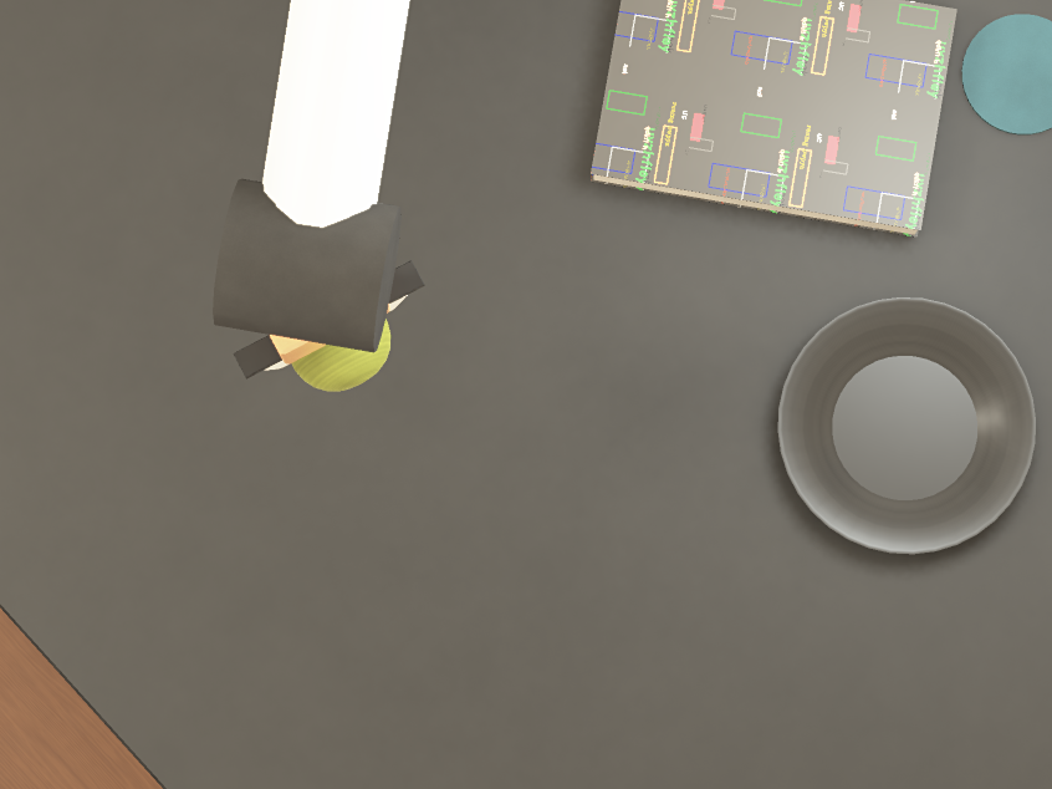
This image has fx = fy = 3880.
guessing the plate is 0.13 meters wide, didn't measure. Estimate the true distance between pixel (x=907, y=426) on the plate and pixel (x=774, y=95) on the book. Measured in 3D, the distance from pixel (x=907, y=426) on the plate to pixel (x=774, y=95) on the book is 0.25 meters.
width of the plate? The width of the plate is 0.18 meters.
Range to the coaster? Along the camera's viewing axis, the coaster is 2.77 meters out.
